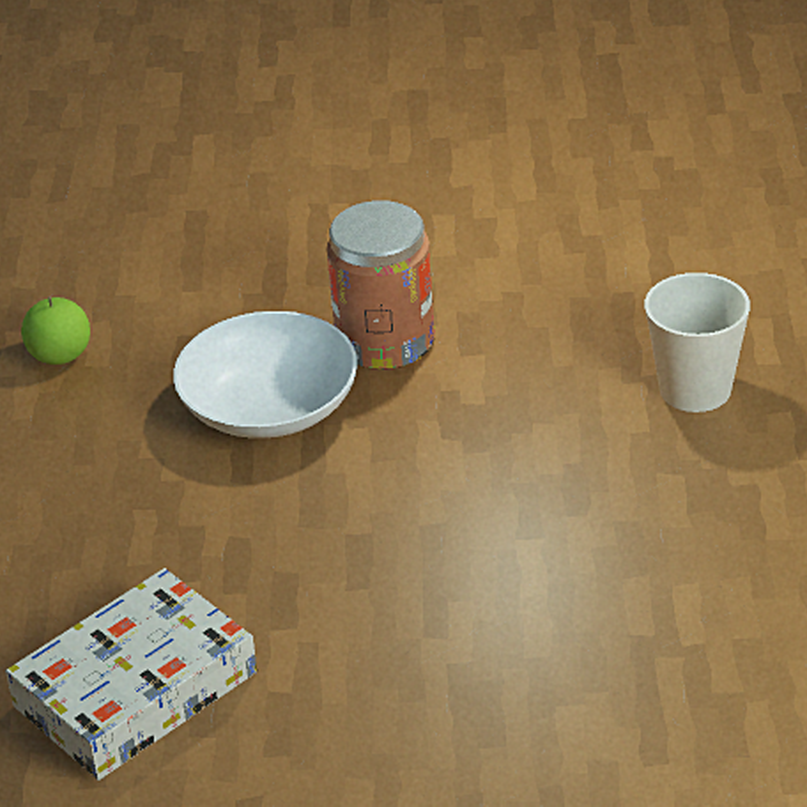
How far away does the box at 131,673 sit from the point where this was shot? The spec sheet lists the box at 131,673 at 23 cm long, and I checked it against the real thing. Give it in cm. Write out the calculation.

Physical size: about 23.0 cm (given)
Edge pixels: (43, 731), (221, 612)
Size in pixels = sqrt((221 - 43)^2 + (731 - 612)^2) = 214 px
Focal length: about 2450 px
Distance from the camera = focal length * physical size / size in pixels = 2450 * 23.0 / 214 = 263.3 cm
